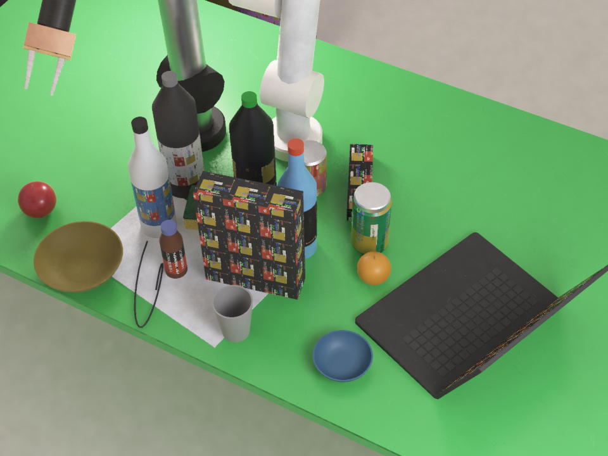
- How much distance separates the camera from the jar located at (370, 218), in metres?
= 2.02
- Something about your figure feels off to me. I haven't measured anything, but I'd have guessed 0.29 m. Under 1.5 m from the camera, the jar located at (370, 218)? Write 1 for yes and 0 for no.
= 0
